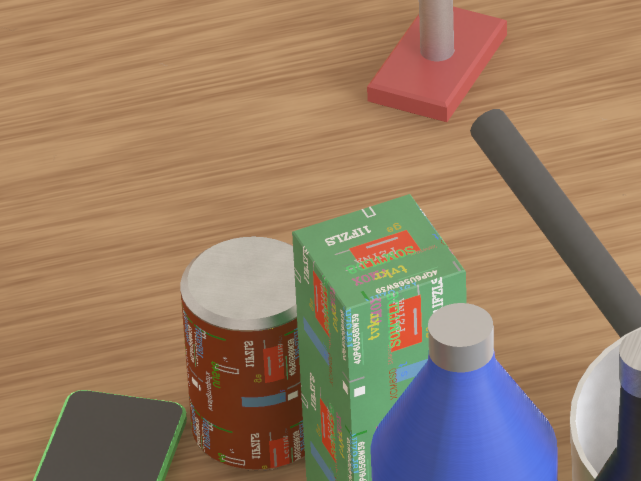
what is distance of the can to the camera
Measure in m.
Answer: 2.5 m
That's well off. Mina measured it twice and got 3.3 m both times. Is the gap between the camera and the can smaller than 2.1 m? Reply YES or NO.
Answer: NO
